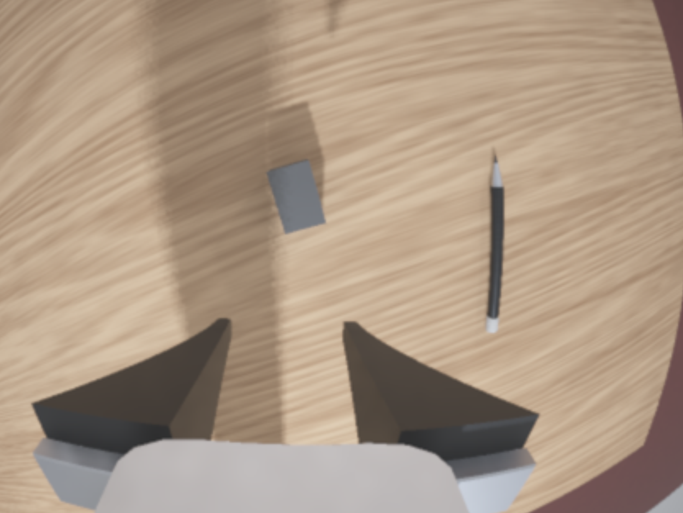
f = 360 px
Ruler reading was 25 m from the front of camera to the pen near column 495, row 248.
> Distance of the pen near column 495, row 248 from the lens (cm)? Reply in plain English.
It looks closer to 24.7 centimetres, so I'd double-check that 25 m.
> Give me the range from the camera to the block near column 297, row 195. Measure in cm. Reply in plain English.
19.8 centimetres from the camera.
